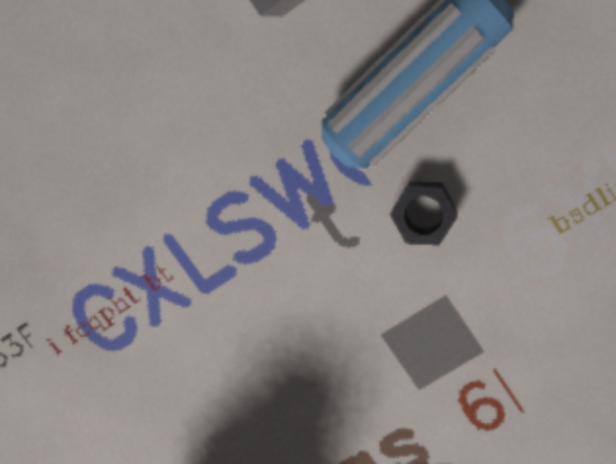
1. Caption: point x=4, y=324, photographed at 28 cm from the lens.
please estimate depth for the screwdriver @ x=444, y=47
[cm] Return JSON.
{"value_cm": 21.9}
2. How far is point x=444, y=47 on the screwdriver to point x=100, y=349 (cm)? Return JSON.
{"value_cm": 13.9}
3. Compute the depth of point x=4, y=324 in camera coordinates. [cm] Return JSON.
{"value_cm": 28}
